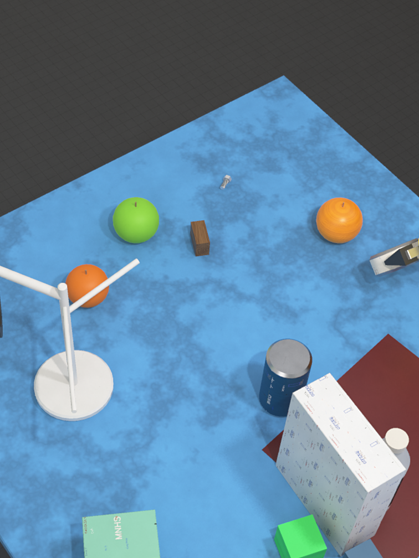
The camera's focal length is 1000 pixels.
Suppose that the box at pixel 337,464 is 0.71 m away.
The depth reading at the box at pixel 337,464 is 0.71 m.
